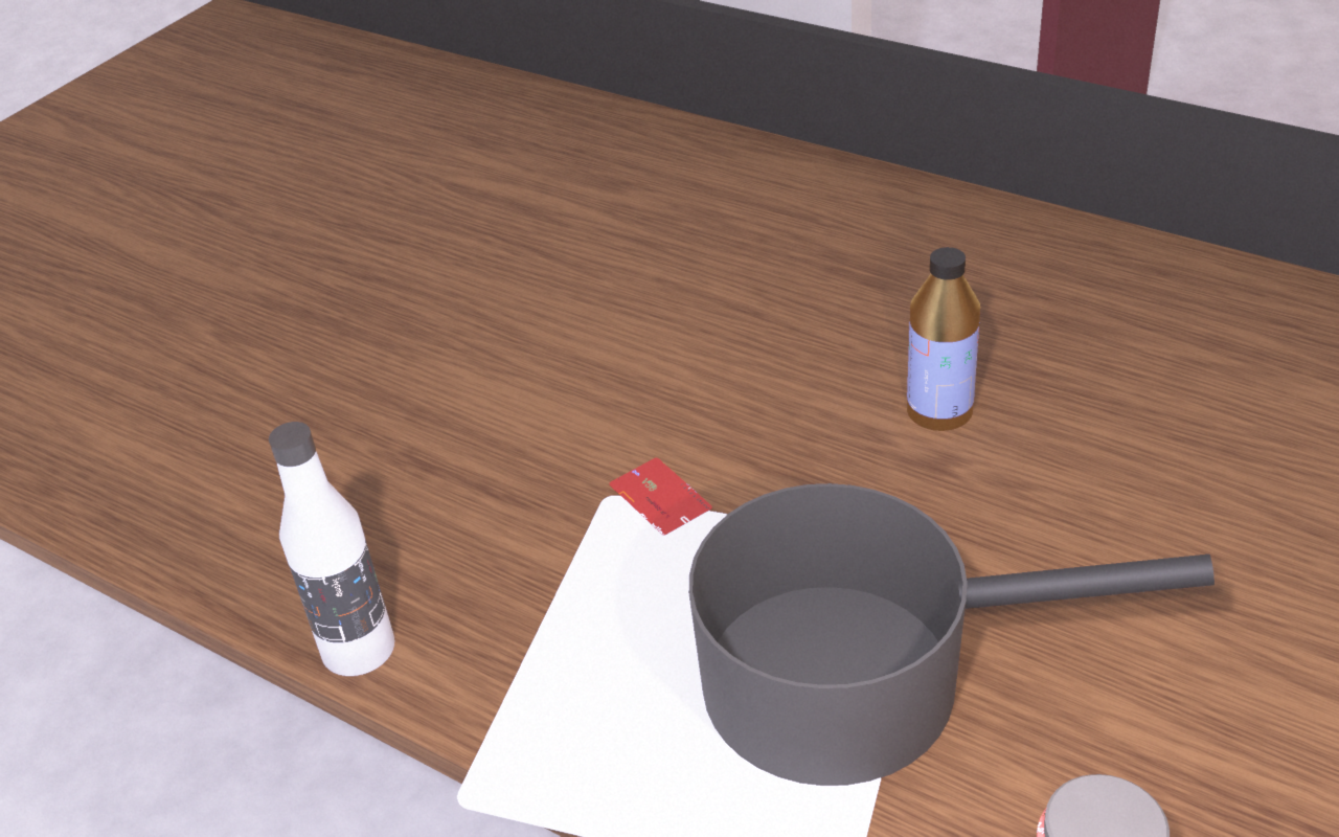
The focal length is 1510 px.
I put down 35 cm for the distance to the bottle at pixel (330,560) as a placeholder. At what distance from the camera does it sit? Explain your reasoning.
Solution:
Physical size: about 5.8 cm
Endpoints: (288, 560), (363, 535)
Size in the image = sqrt((363 - 288)^2 + (560 - 535)^2) = 79 px
Depth = focal length * physical size / size in the image = 1510 * 5.8 / 79 = 110.9 cm
